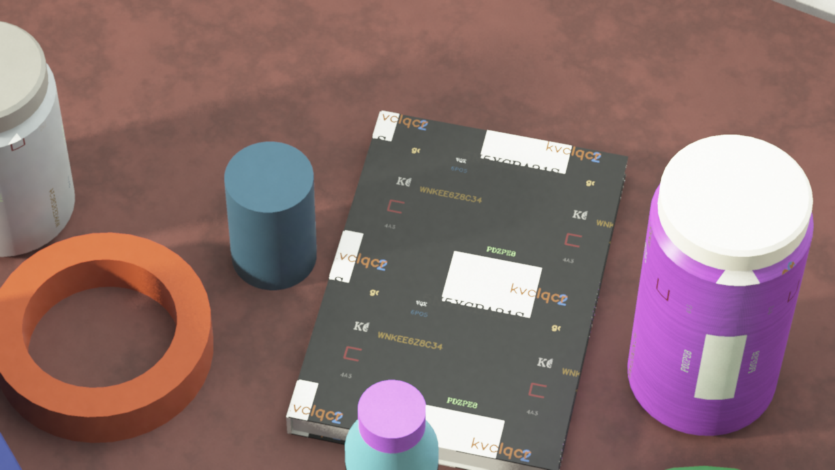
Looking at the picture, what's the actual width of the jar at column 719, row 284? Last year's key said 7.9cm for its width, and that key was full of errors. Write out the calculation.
Depth: about 110.5 cm
Edges: (641, 273), (797, 297)
Apparent size = sqrt((797 - 641)^2 + (297 - 273)^2) = 158 px
Focal length: about 2410 px
Actual size = depth * apparent size / focal length = 110.5 * 158 / 2410 = 7.2 cm
